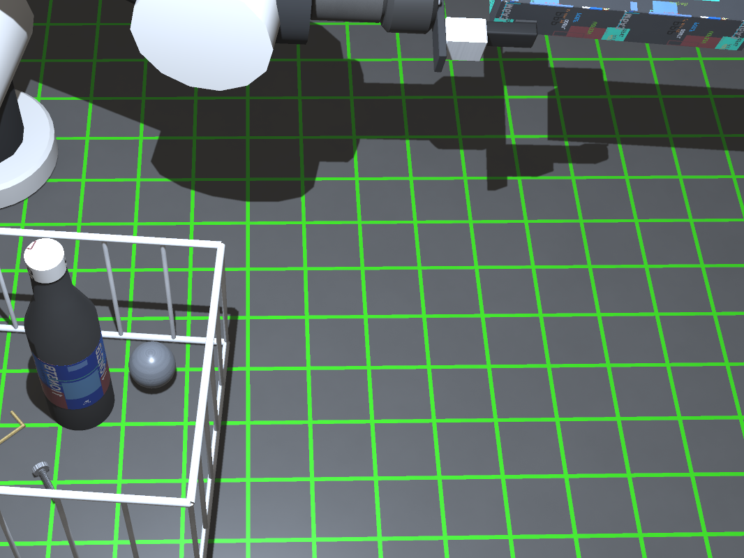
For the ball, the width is 4.2 centimetres.
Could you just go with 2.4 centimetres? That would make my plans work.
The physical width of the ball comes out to 4.2 centimetres.
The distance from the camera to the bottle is 99.7 centimetres.
